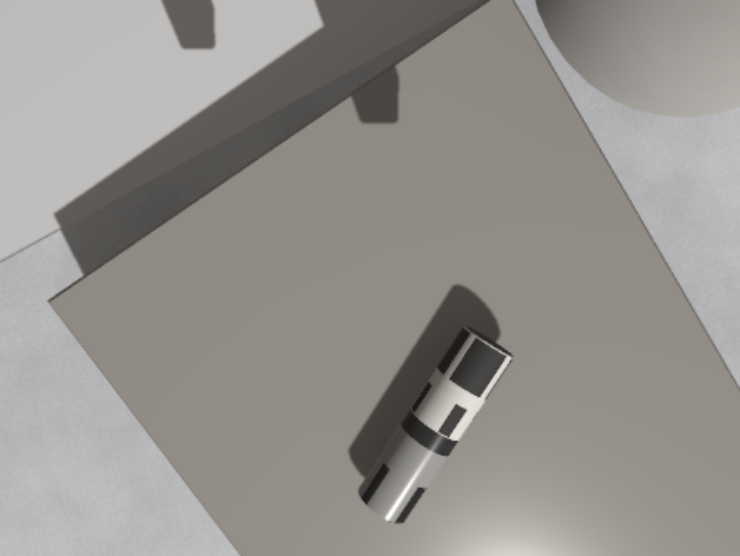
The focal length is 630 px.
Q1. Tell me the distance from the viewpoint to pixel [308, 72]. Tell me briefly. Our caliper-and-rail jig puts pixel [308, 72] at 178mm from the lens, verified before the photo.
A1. That's given as 178mm.

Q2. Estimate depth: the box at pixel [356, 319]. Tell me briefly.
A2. Depth: 158mm.

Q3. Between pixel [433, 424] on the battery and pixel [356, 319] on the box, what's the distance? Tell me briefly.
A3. It comes to 33mm.

